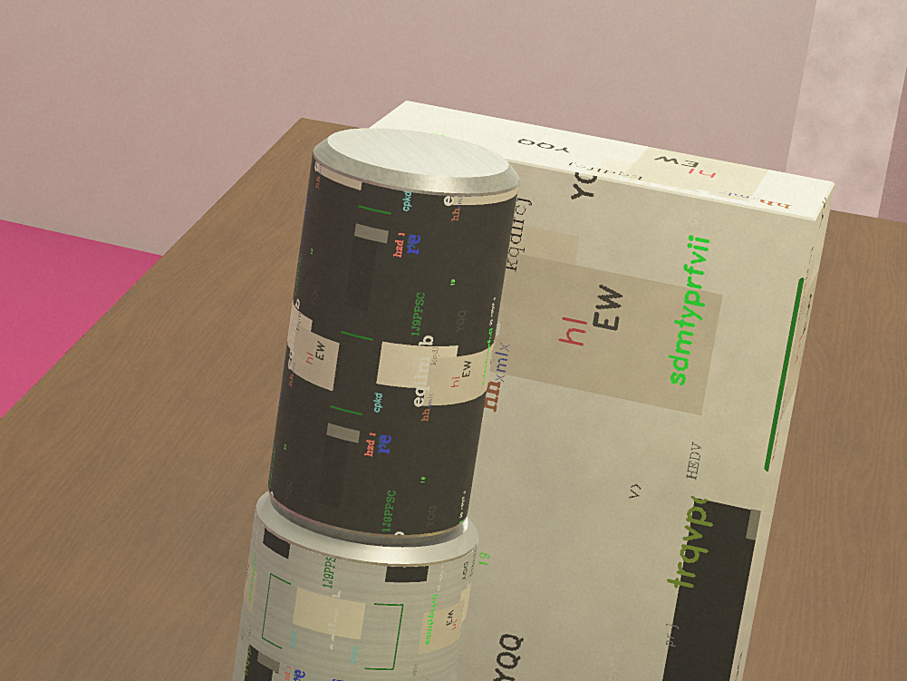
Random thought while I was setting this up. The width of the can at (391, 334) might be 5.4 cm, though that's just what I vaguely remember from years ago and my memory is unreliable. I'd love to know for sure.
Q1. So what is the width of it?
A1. 6.5 cm

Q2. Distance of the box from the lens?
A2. 107.7 cm

